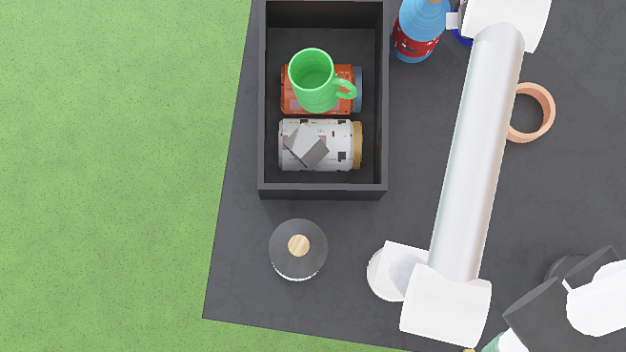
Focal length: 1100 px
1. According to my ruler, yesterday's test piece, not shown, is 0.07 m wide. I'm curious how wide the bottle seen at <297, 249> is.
roughly 0.08 m
